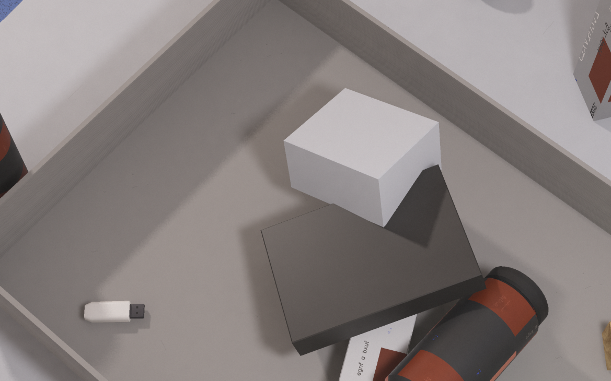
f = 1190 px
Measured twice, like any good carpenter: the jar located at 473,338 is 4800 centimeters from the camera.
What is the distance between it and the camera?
About 91.7 centimeters, going by the photo. Is 4800 centimeters a typo?
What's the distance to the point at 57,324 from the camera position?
101.7 centimeters
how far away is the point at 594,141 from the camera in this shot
109.4 centimeters
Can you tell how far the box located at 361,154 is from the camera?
96.2 centimeters
